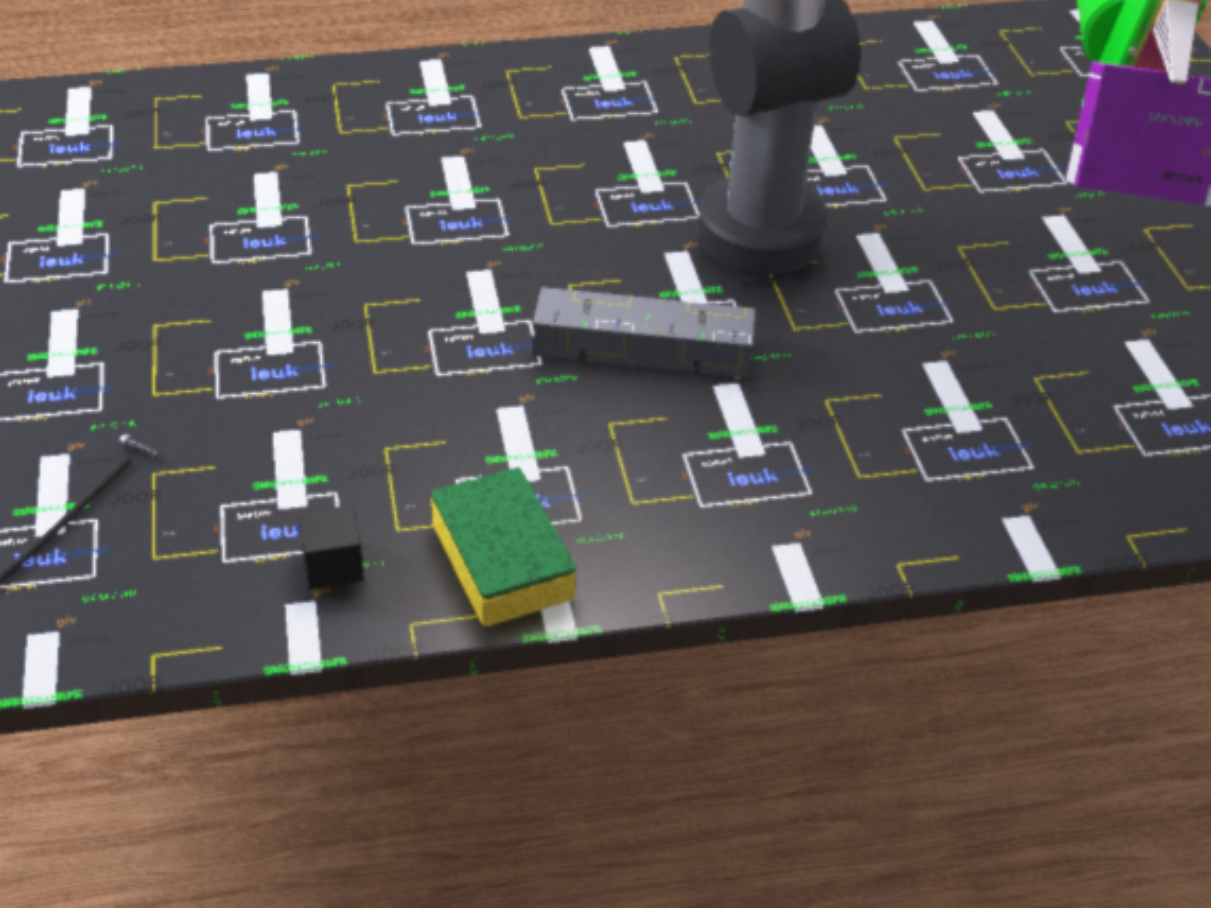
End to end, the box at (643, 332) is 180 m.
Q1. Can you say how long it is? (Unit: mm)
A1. I think there's been a mix-up: it looks like 176 millimetres, not 180 m.

